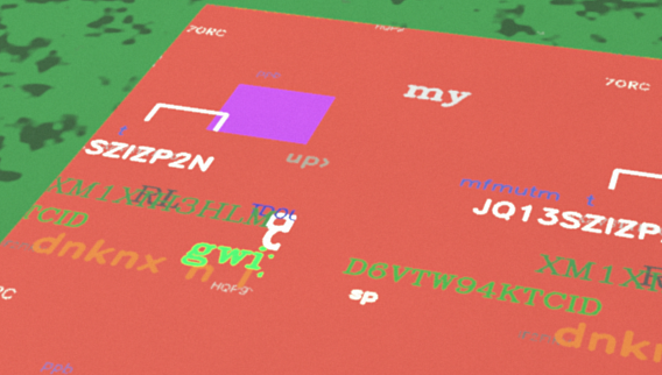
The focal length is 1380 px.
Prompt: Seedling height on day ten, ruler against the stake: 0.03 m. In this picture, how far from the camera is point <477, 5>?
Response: 0.345 m

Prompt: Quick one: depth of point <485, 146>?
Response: 0.25 m

